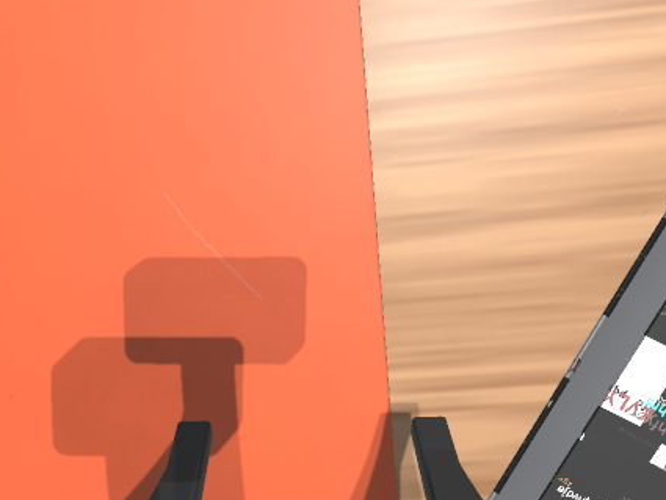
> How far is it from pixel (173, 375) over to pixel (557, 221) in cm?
12.3 cm
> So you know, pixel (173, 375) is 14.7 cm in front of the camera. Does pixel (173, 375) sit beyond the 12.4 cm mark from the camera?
yep
